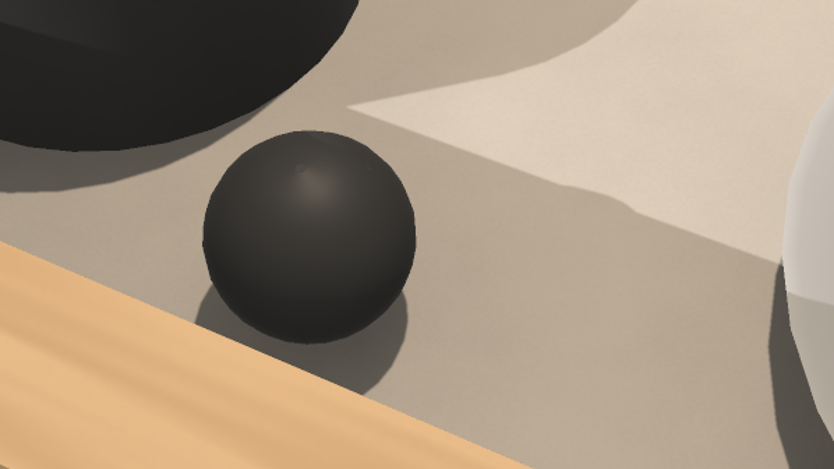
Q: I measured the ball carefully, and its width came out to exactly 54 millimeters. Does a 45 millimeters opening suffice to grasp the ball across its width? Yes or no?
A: no
